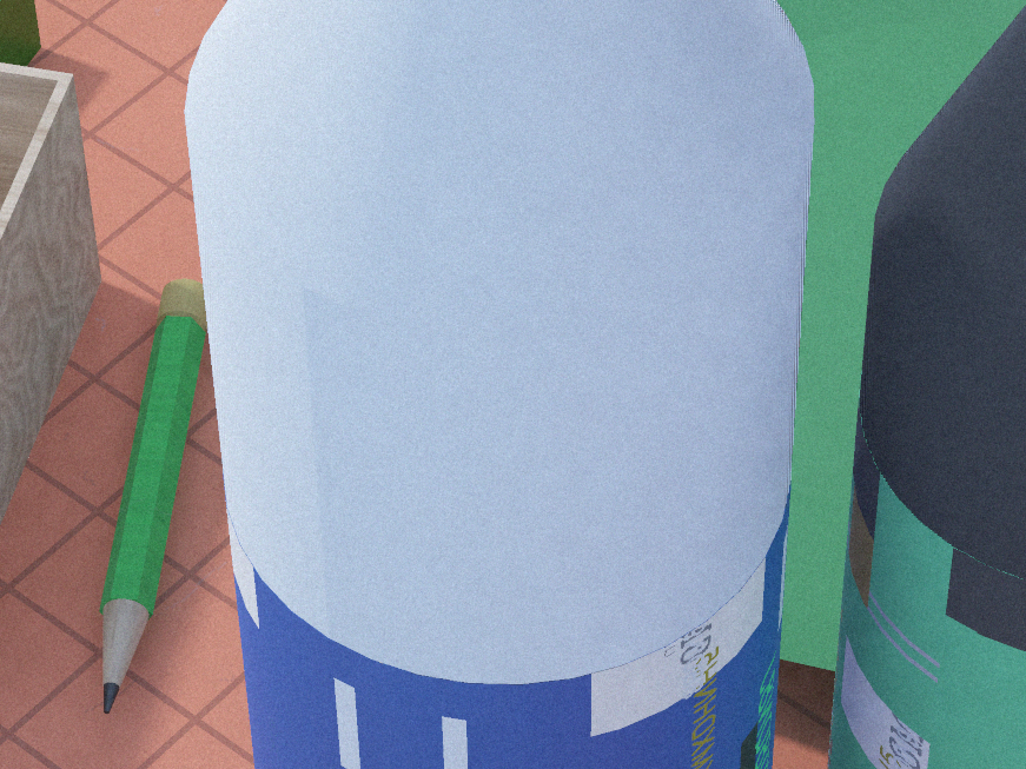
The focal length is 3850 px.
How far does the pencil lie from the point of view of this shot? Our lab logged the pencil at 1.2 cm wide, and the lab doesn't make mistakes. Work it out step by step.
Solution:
Actual span ≈ 1.2 cm (given)
Edges: (122, 491), (173, 501)
Span in the image = √((173 − 122)² + (501 − 491)²) = 52 px
Depth = focal length × actual span / span in the image = 3850 × 1.2 / 52 = 88.8 cm
